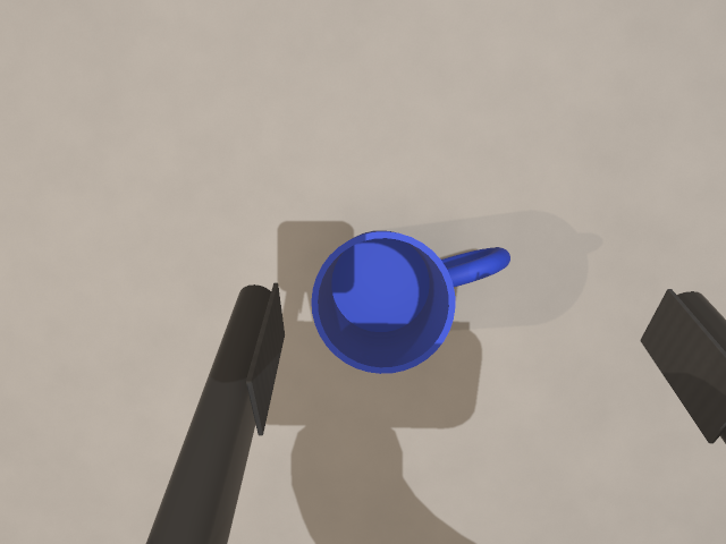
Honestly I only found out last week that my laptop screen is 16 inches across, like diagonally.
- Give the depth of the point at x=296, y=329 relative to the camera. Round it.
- 11 inches
